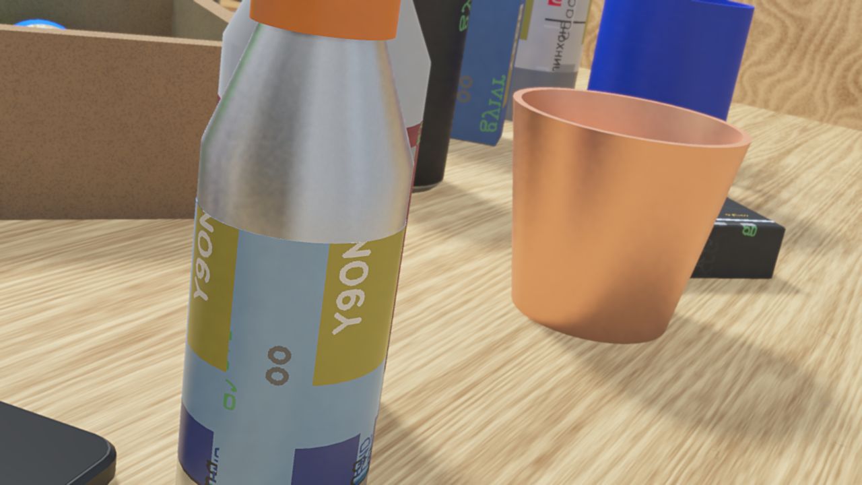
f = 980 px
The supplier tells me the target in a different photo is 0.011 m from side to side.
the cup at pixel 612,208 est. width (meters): 0.072
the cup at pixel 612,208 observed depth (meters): 0.337
